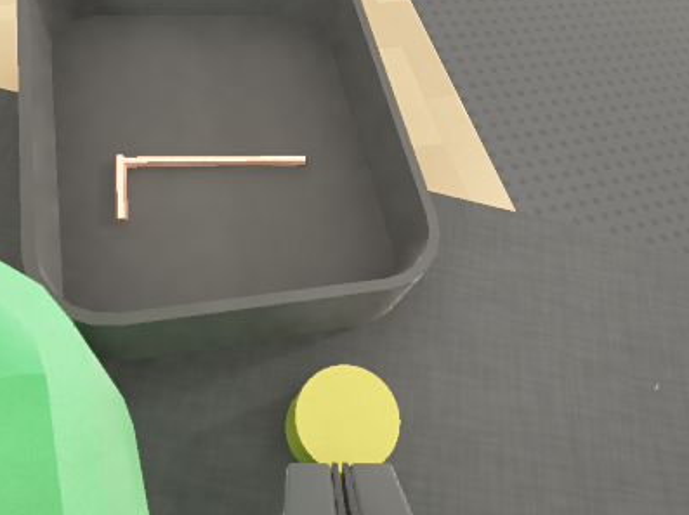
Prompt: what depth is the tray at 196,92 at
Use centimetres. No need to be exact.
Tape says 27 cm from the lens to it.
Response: 27

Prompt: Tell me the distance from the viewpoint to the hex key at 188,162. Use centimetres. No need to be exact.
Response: 24

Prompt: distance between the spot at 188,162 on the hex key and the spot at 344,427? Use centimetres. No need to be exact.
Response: 14

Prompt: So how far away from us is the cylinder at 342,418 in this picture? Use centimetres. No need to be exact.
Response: 19

